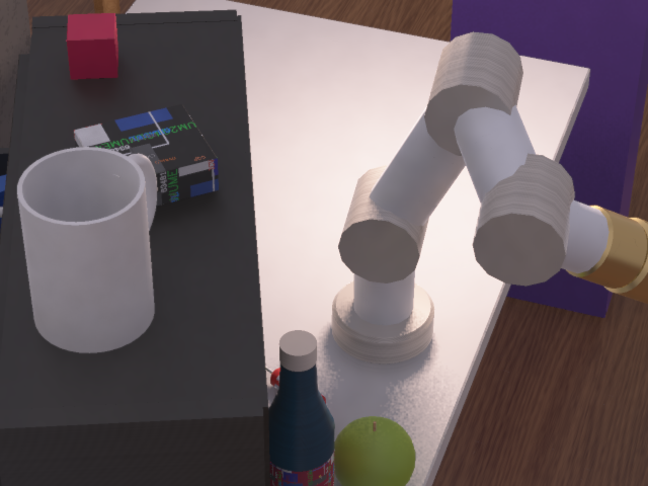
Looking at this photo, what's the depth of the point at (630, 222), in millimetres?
Around 1525 mm

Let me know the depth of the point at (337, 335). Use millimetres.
Around 1726 mm

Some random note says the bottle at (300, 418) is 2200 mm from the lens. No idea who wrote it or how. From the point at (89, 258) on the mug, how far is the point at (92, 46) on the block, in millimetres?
Around 310 mm

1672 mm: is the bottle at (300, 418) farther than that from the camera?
No

